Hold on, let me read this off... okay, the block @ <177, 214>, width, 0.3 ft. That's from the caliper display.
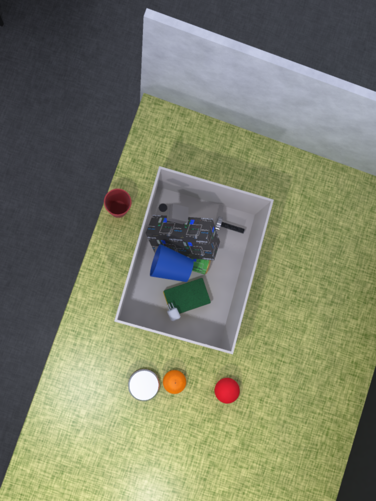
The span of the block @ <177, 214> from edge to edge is 0.3 ft.
